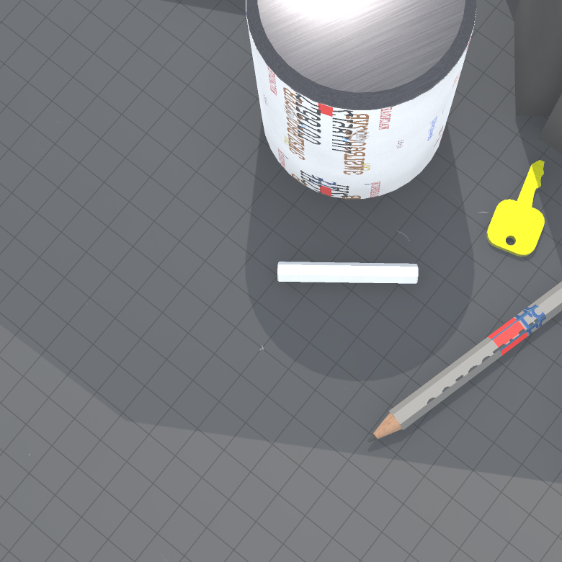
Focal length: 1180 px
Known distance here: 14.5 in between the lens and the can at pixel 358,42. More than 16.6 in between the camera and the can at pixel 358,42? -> Nope.
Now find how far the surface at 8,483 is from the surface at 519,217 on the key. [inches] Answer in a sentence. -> I get 8.7 in.
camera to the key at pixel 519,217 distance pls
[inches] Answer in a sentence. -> The depth is 18.3 in.
